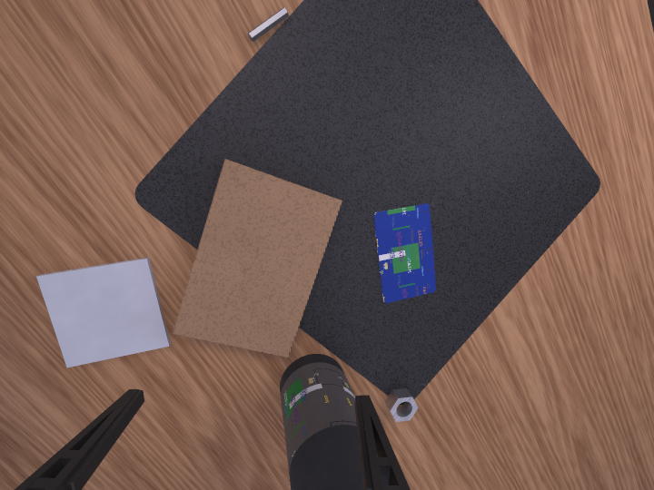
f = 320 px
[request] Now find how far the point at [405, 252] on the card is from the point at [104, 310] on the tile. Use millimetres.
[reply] 250
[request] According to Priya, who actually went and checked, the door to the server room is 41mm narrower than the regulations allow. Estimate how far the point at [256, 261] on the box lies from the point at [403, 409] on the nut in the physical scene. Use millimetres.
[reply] 216
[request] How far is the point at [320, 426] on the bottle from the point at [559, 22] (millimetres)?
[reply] 389
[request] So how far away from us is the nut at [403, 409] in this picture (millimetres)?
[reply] 317
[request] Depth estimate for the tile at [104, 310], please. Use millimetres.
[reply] 241
